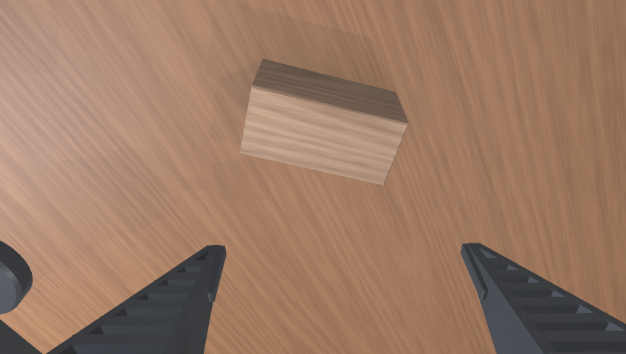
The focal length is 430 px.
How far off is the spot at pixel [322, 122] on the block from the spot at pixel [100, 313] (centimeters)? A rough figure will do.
32

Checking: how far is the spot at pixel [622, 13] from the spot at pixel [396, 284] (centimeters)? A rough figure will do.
27

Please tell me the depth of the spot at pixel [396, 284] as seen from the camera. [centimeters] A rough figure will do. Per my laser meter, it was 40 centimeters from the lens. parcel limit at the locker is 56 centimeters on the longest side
40

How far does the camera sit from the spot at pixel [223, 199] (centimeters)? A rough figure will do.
35

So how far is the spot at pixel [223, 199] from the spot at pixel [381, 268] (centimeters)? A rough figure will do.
16

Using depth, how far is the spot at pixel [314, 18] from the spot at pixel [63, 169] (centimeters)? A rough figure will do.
23

